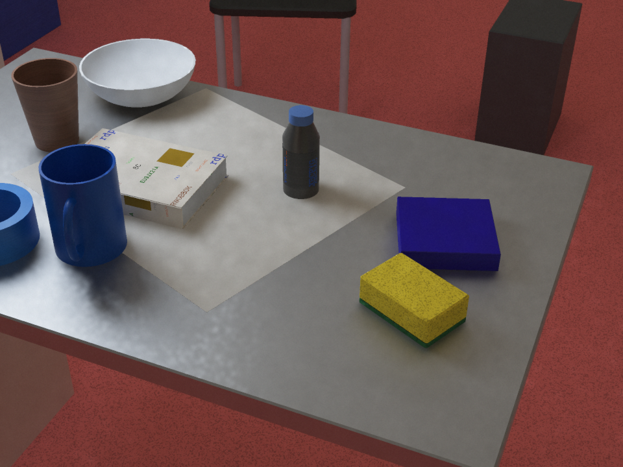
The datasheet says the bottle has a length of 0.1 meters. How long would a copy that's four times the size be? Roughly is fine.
Going by the figure you gave, it's 0.4 meters.
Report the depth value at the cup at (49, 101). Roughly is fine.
The depth is 0.99 meters.
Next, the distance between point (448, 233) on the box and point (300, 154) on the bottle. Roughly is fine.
It comes to 0.17 meters.
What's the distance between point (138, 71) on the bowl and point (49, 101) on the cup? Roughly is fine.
0.21 meters
